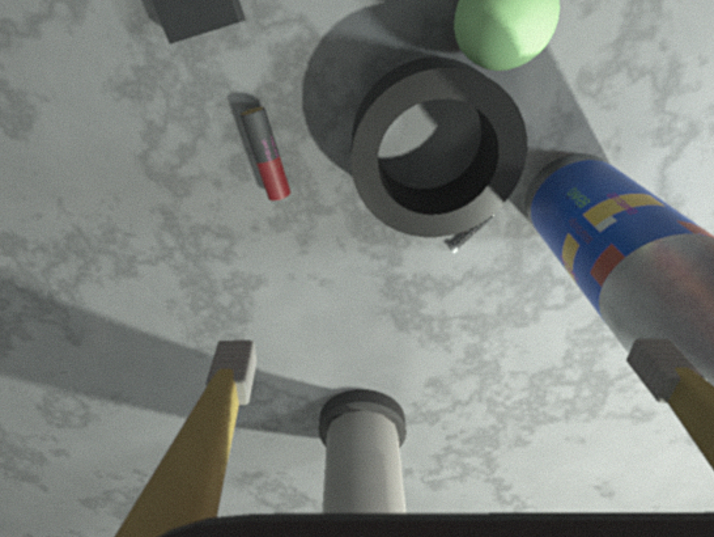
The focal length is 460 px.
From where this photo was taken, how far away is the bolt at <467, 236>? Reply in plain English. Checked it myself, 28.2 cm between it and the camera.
28.2 cm.

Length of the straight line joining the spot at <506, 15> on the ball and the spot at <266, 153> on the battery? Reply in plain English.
I get 13 cm.

